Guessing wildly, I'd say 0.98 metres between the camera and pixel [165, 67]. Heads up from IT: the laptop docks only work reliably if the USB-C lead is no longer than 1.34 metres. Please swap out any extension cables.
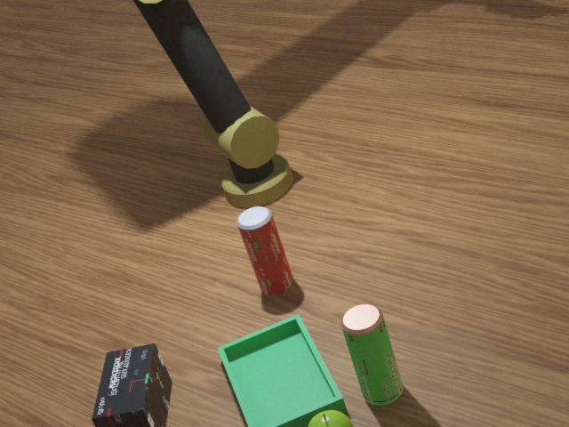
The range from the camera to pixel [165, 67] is 2.33 metres.
